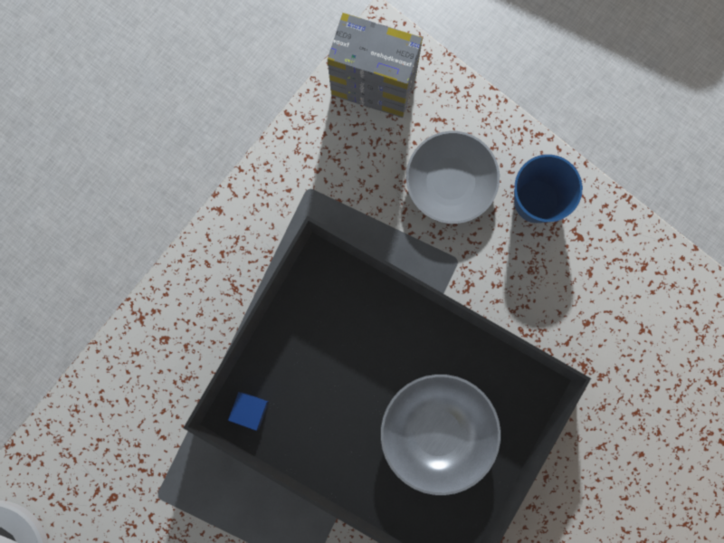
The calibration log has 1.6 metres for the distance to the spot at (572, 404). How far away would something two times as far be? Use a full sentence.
That comes to 3.2 metres.

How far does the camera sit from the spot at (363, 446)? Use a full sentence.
The spot at (363, 446) is at a depth of 1.71 metres.

